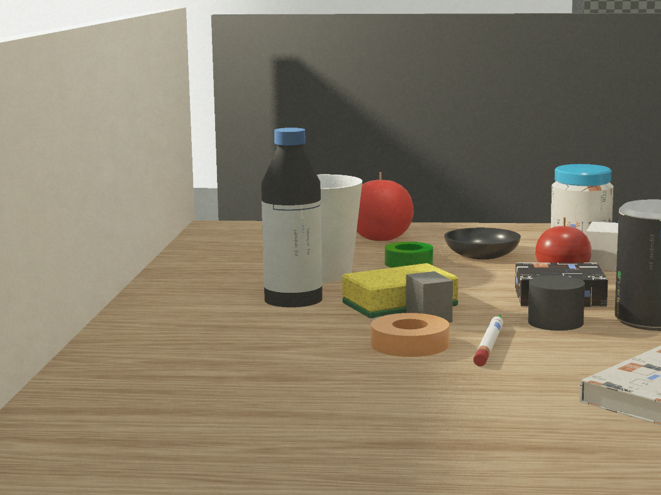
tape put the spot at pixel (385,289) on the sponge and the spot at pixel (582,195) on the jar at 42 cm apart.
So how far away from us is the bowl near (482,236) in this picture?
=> ~189.2 cm
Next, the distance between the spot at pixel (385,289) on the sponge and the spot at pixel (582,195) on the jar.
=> 42 cm
